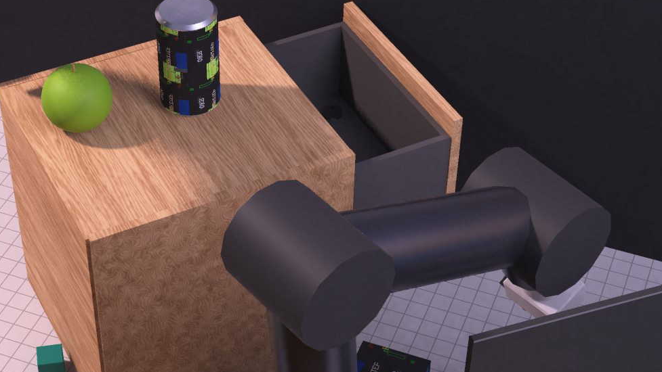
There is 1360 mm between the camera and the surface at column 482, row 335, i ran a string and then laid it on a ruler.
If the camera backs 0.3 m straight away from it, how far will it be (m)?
1.66 m.
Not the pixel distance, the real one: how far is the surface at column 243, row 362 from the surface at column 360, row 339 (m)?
0.196 m.
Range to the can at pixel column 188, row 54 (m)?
1.812 m.
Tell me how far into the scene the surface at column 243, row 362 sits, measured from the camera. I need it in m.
1.983 m.
